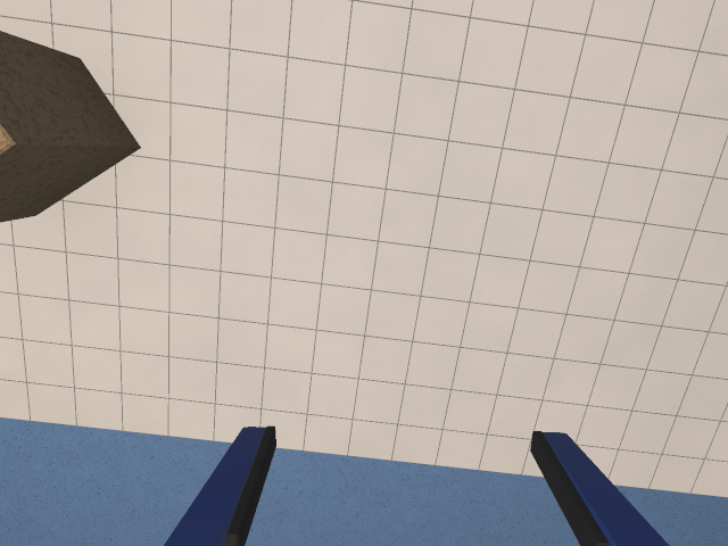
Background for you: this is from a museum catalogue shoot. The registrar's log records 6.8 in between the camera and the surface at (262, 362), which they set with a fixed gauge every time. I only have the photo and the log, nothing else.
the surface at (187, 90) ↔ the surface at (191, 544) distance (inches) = 5.4
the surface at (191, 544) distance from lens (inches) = 2.3
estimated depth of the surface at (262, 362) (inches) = 6.8
